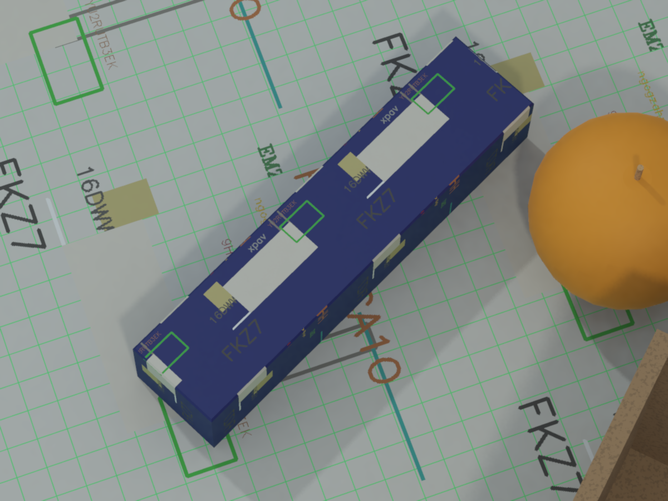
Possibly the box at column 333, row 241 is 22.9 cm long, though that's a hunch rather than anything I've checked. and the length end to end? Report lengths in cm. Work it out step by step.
Distance ≈ 110.6 cm
Opposite edges: (167, 404), (500, 74)
Size in the image = √((500 - 167)² + (404 - 74)²) = 469 px
Focal length ≈ 2780 px
Physical size = distance × size in the image / focal length = 110.6 × 469 / 2780 = 18.7 cm
